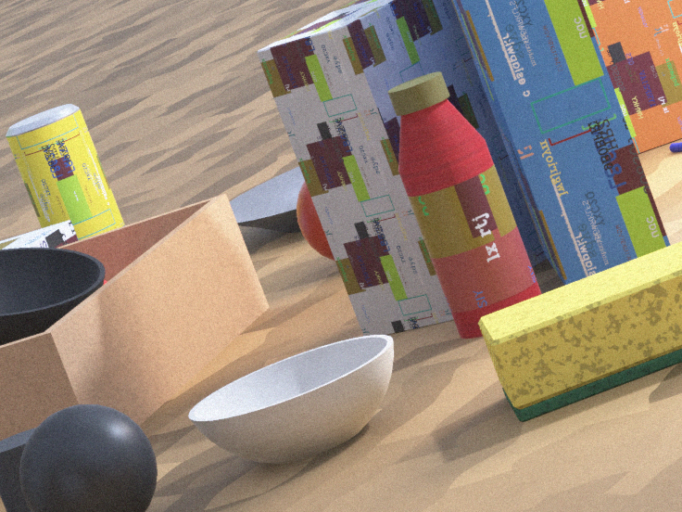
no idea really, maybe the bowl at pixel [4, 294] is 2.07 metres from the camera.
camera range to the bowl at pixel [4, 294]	2.23 metres
